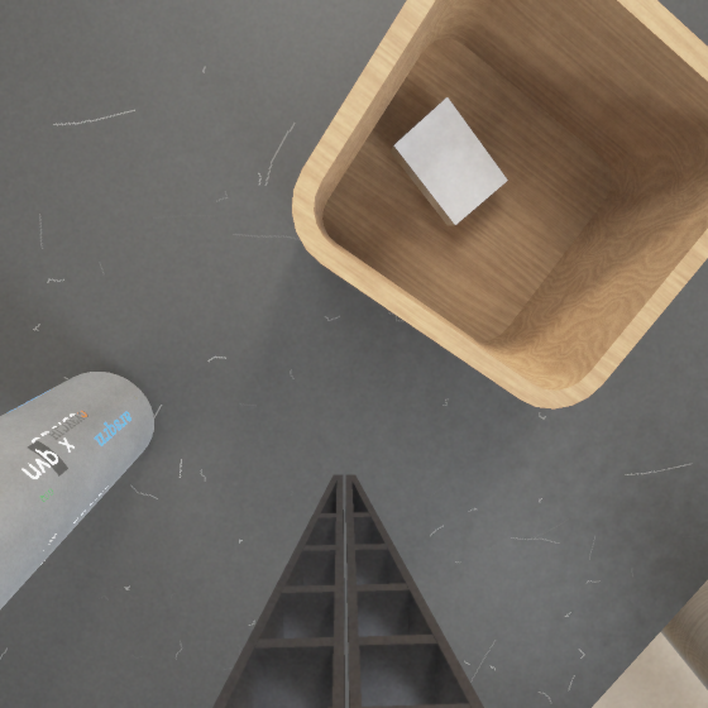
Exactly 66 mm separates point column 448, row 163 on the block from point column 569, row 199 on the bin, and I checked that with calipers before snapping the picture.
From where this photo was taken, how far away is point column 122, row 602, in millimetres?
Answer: 278
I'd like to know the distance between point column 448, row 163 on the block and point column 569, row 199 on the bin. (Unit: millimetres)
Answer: 66
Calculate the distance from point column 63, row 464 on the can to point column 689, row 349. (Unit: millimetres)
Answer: 296
